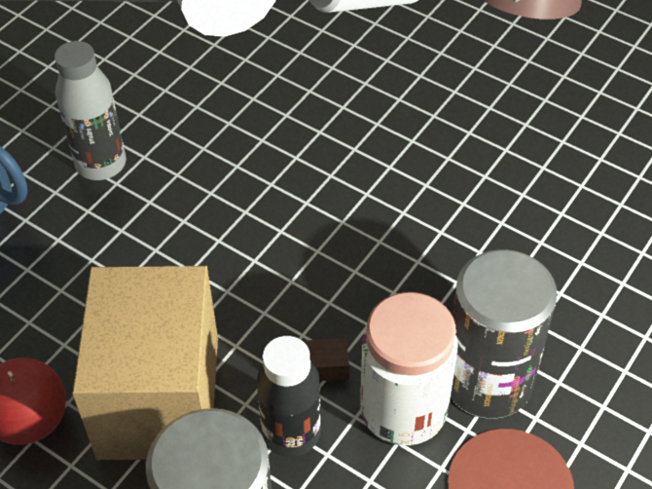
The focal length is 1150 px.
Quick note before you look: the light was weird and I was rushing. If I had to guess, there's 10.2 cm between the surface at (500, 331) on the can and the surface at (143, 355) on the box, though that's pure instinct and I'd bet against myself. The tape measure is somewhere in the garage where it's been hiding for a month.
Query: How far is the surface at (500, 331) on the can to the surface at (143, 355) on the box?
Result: around 23.3 cm
